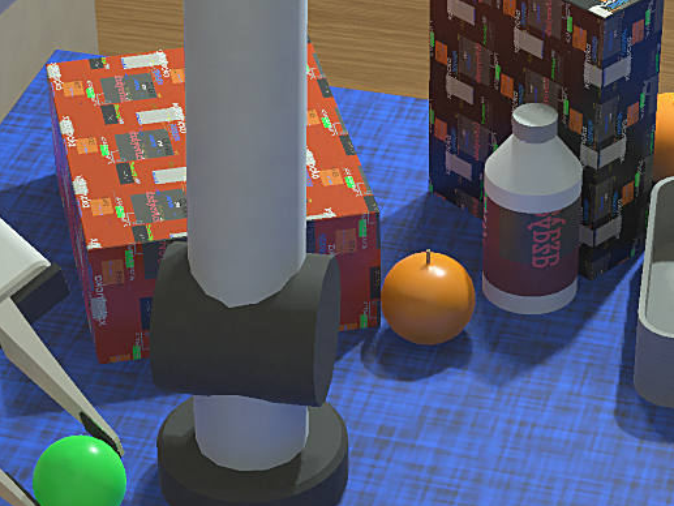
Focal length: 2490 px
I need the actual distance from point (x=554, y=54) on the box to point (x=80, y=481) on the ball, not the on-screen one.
66.4cm

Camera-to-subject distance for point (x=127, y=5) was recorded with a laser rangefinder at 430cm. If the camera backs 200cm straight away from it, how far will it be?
630cm

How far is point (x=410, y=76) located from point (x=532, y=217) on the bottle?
230.3cm

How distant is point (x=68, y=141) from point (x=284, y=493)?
37.6cm

